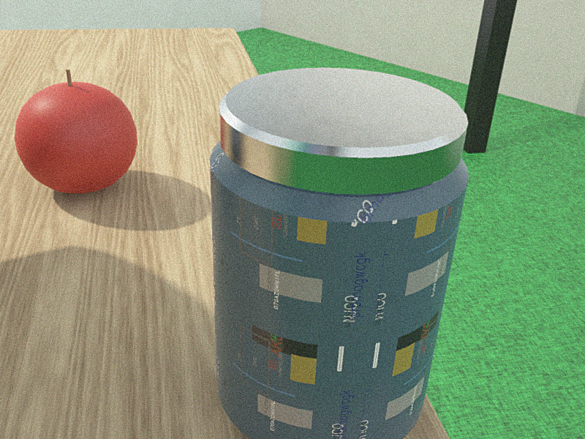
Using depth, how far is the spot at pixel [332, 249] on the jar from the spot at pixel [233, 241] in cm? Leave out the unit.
3.4
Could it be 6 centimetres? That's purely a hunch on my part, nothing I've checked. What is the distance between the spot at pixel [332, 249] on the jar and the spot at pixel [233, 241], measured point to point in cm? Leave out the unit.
3.4
